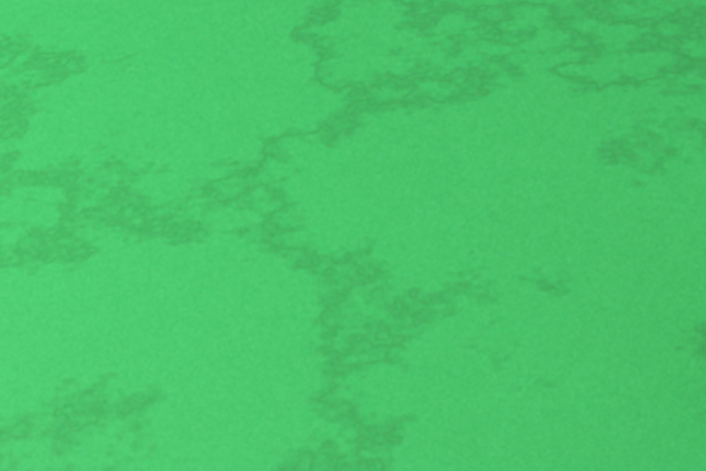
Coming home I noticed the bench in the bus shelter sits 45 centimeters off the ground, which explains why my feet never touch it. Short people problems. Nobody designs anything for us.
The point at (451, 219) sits 76.3 centimeters from the camera.
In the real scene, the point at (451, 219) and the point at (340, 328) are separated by 6.7 centimeters, point to point.
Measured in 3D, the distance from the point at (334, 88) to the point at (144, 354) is 16.1 centimeters.
